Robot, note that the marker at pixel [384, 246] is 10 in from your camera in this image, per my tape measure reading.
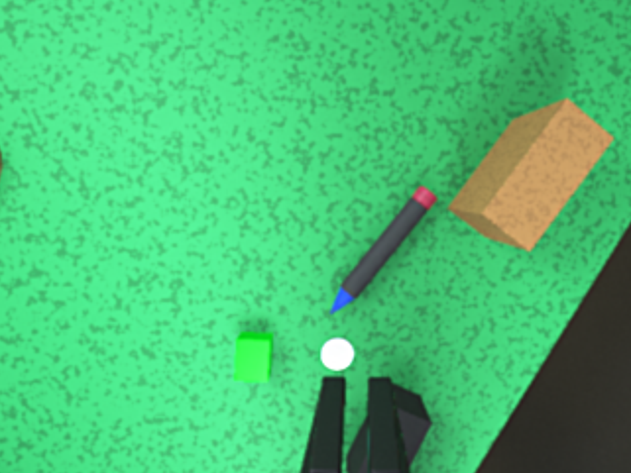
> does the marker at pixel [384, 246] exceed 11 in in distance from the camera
no
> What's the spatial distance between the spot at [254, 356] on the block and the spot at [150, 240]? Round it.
4 in
